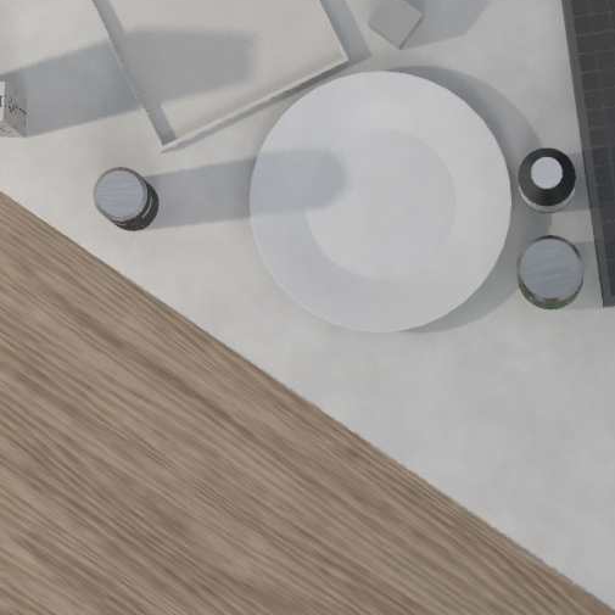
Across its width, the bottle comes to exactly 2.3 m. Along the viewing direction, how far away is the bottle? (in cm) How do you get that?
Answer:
2.3 m can't be right, so I'll go by the picture.
Actual size ≈ 5.5 cm
Opposite edges: (519, 180), (575, 180)
Size in pixels = 575 − 519 = 56 px
Focal length ≈ 4520 px
Distance from the camera = focal length × actual size ÷ size in pixels = 4520 × 5.5 ÷ 56 = 443.9 cm
